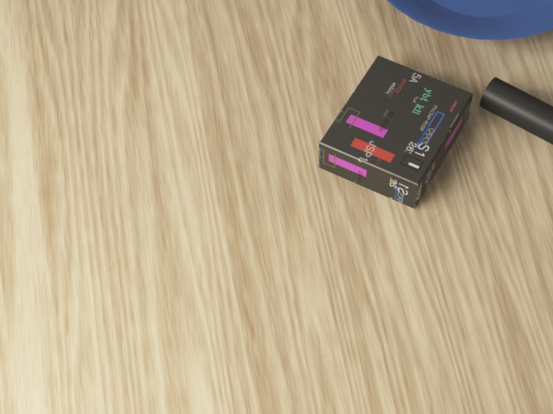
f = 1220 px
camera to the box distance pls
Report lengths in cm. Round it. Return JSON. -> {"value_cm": 85}
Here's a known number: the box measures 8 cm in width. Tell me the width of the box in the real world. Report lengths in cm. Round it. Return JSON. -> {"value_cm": 8}
